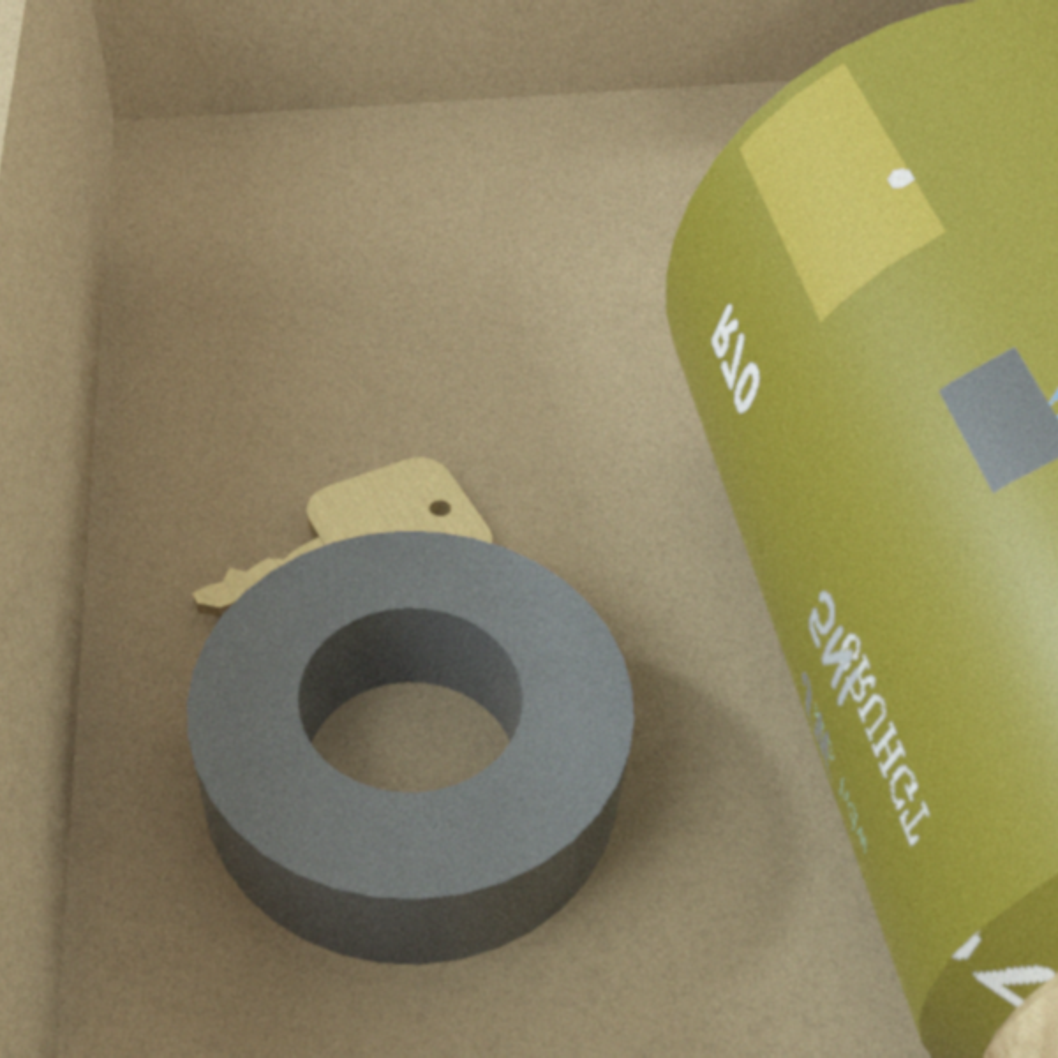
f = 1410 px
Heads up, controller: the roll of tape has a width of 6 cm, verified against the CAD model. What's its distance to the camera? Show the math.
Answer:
Actual span: about 6.0 cm, as given
Opposite edges: (191, 747), (628, 747)
Span in the image = 628 - 191 = 437 px
Depth = focal length * actual span / span in the image = 1410 * 6.0 / 437 = 19.4 cm
